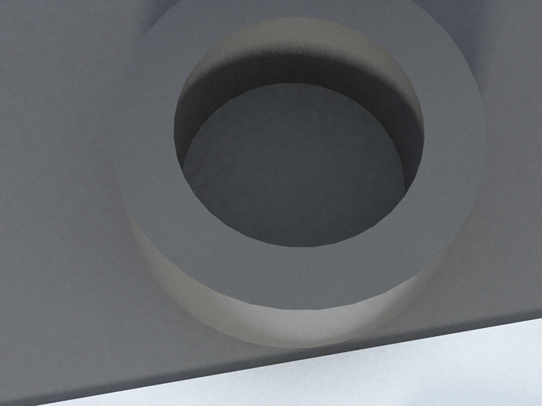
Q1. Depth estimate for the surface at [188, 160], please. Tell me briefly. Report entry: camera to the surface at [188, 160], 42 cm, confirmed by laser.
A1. Depth: 42 cm.

